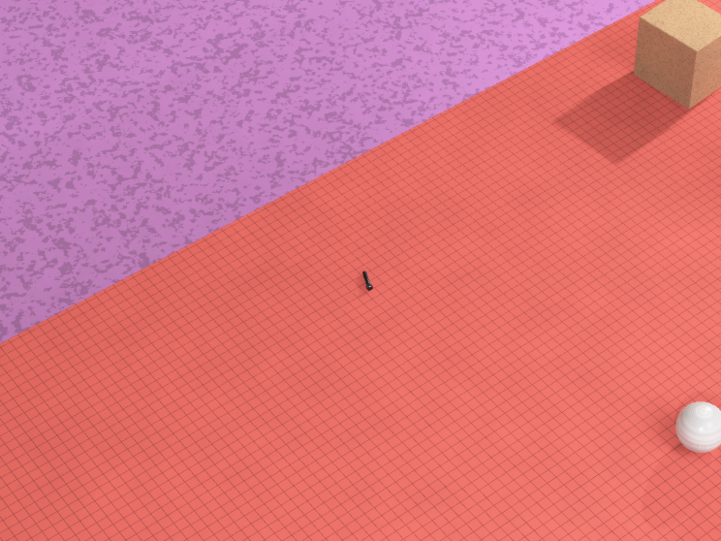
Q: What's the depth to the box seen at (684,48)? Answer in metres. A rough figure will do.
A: Roughly 1.8 metres.
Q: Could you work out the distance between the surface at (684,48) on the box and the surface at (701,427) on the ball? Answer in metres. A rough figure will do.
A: Somewhere around 0.5 metres.
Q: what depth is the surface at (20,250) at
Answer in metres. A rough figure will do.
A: 2.6 metres or so.
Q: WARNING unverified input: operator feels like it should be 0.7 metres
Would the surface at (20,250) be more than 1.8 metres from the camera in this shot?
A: yes
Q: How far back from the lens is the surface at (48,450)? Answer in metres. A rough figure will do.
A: Close to 1.5 metres.
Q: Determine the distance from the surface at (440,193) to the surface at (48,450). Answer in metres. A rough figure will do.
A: Looks like 0.5 metres.
